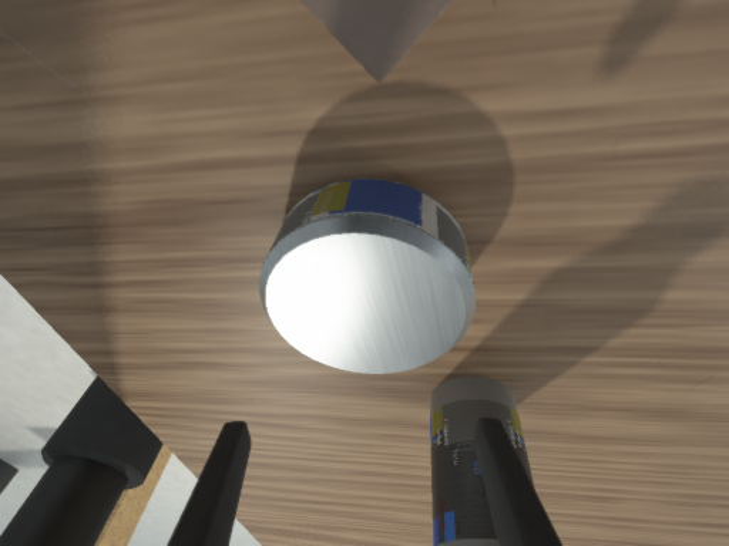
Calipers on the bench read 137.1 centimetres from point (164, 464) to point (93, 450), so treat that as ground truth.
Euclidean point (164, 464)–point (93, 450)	137.1 centimetres
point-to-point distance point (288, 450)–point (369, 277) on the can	17.5 centimetres
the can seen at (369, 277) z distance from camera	9.6 centimetres
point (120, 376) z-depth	19.2 centimetres
